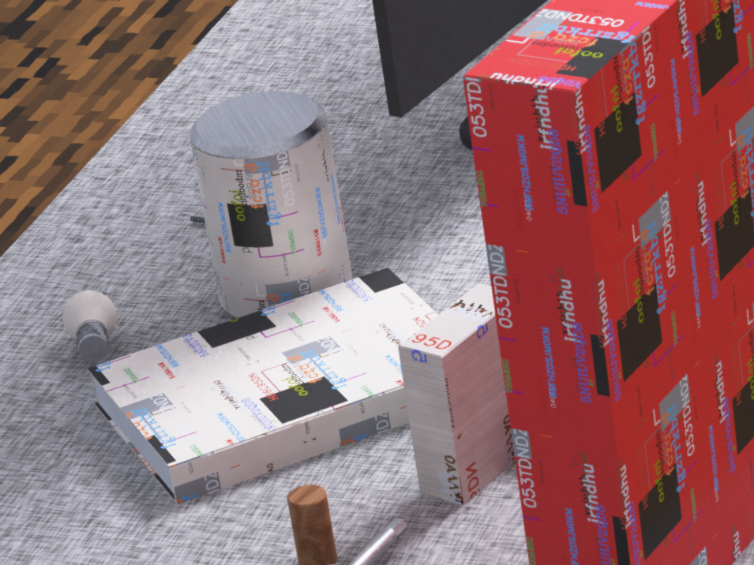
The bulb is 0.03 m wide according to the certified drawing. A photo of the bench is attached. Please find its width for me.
0.03 m.

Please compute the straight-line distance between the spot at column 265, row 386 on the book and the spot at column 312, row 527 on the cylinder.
0.16 m.

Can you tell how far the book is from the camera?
1.94 m.

